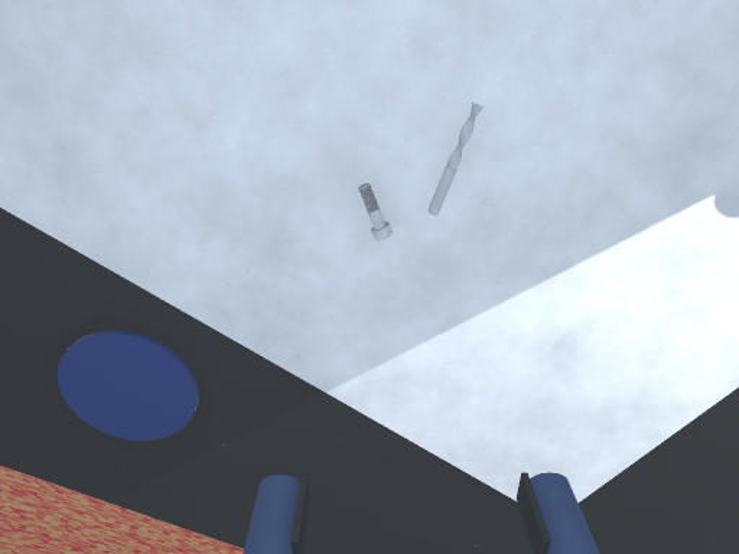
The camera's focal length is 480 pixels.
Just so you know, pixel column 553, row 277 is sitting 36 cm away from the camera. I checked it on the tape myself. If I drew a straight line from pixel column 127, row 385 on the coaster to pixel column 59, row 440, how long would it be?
10.4 cm.
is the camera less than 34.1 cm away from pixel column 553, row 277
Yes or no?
No.
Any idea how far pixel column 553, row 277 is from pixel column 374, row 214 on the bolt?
14.6 cm.
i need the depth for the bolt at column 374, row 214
32.6 cm.
